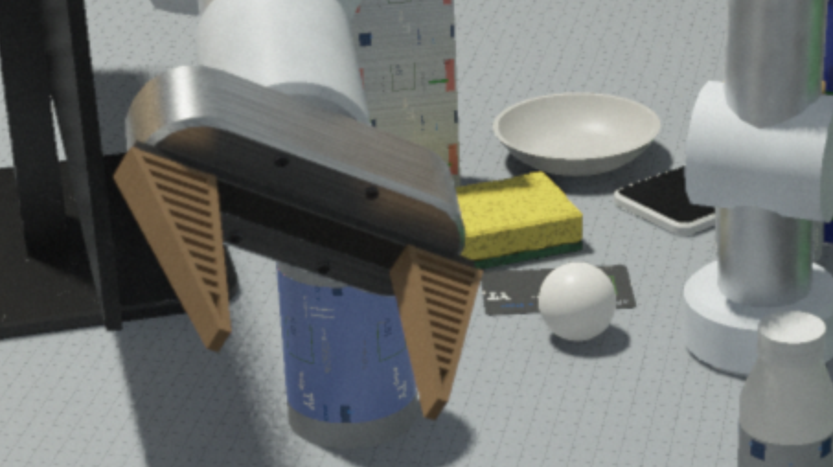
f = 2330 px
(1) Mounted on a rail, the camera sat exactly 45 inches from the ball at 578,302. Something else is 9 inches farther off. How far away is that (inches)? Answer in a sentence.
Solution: That comes to 54 inches.
